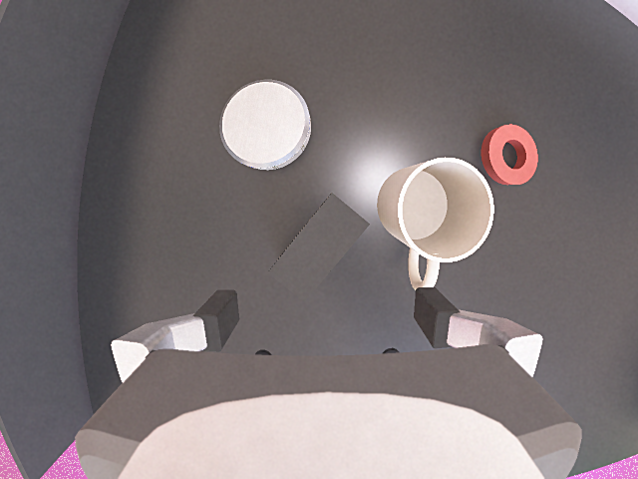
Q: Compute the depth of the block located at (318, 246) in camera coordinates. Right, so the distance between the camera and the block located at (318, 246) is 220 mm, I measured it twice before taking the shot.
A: 220 mm
